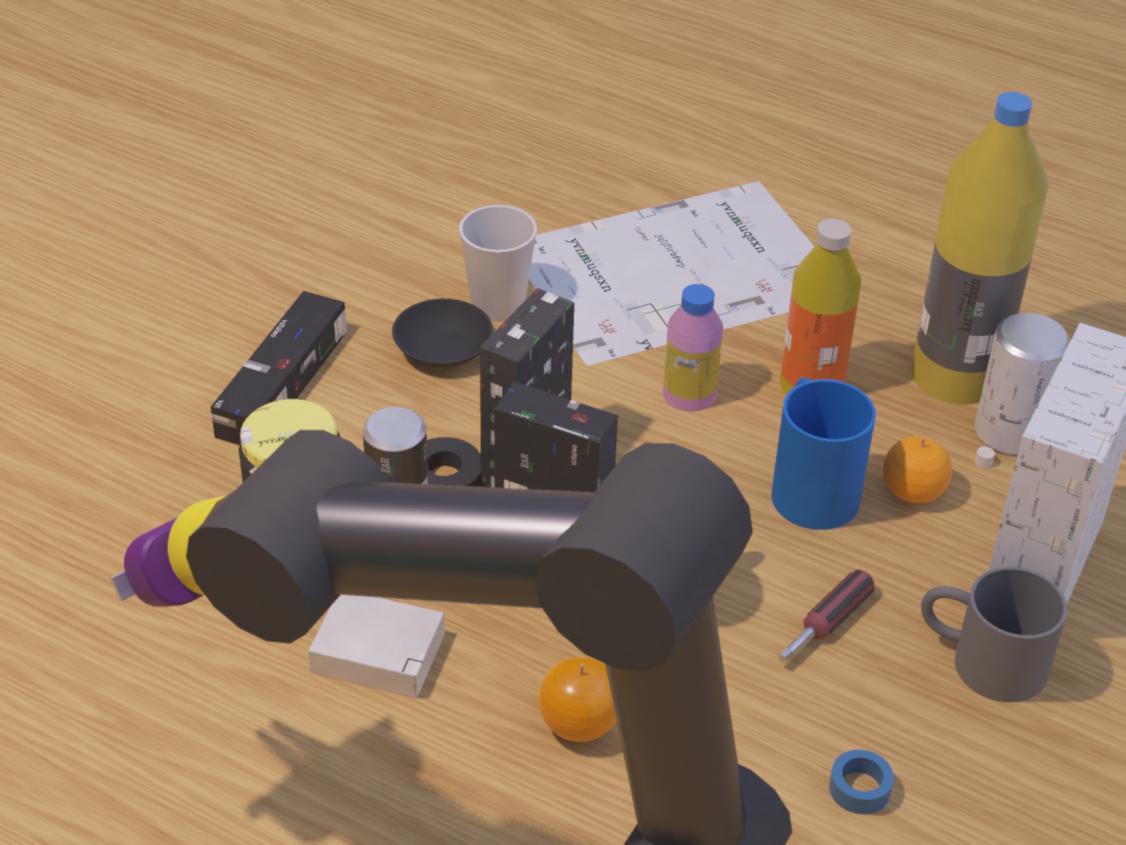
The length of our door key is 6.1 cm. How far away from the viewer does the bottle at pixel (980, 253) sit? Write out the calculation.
Real size ~ 8.6 cm
Edges: (937, 236), (1032, 258)
Apparent size = sqrt((1032 - 937)**2 + (258 - 236)**2) = 98 px
Focal length ~ 1930 px
Depth = focal length * real size / apparent size = 1930 * 8.6 / 98 = 169.4 cm
